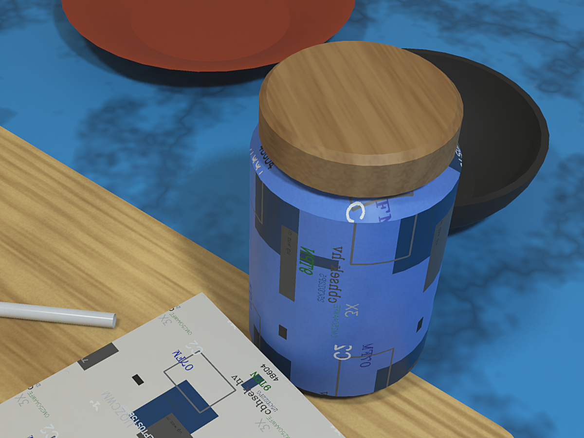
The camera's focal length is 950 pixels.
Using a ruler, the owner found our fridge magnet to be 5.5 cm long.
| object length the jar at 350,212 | 11 cm. |
